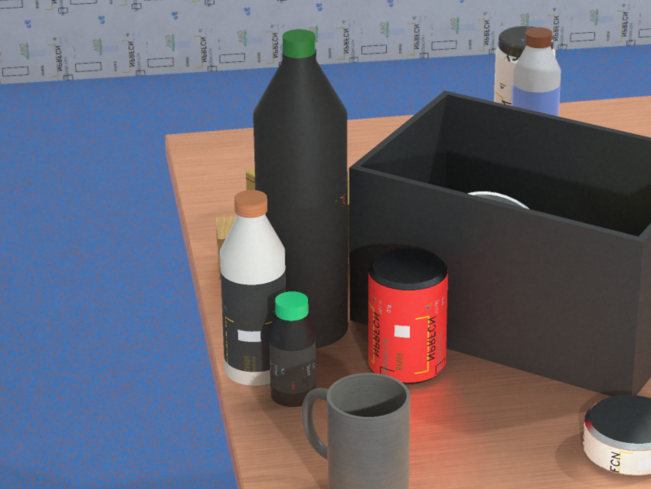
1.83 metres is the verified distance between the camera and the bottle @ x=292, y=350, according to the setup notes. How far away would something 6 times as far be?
10.98 metres

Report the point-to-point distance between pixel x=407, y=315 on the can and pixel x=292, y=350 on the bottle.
~0.11 metres

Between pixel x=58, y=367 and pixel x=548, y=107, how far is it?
~1.35 metres

